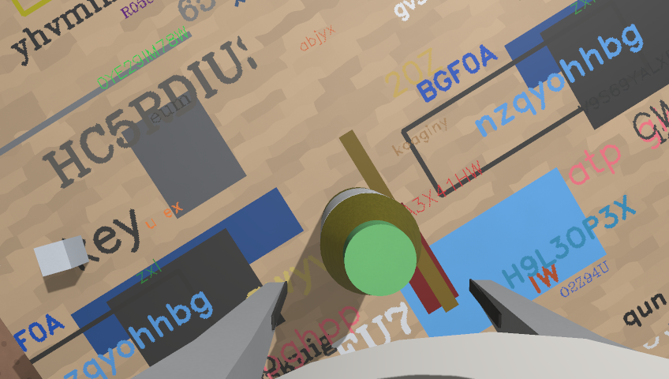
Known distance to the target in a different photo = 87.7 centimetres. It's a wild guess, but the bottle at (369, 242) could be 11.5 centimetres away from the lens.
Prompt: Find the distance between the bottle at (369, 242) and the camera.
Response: 16.1 centimetres

